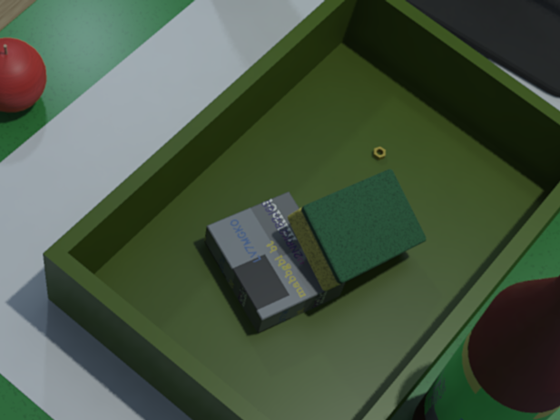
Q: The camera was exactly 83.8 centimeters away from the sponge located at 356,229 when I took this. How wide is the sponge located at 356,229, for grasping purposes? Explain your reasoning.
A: Distance ≈ 83.8 cm (given)
Edges: (338, 190), (375, 266)
Apparent span = √((375 − 338)² + (266 − 190)²) = 85 px
Focal length ≈ 1090 px
Actual span = distance × apparent span ÷ focal length = 83.8 × 85 ÷ 1090 = 6.5 cm
